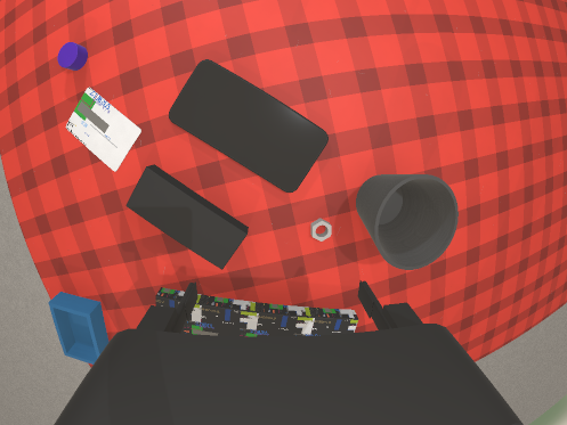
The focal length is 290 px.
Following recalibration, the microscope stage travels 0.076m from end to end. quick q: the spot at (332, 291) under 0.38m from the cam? yep
